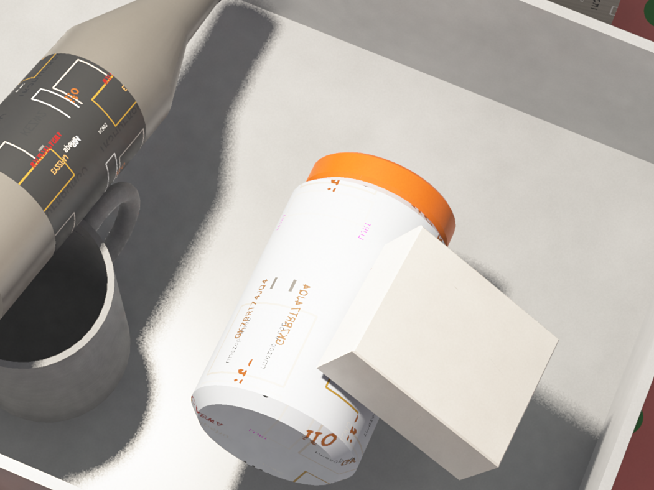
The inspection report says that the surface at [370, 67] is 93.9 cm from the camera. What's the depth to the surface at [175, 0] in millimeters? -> 838 millimeters.
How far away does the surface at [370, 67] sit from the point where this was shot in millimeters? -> The depth is 939 millimeters.
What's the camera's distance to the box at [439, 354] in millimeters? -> Depth: 760 millimeters.
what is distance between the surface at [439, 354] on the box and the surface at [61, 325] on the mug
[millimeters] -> 212 millimeters
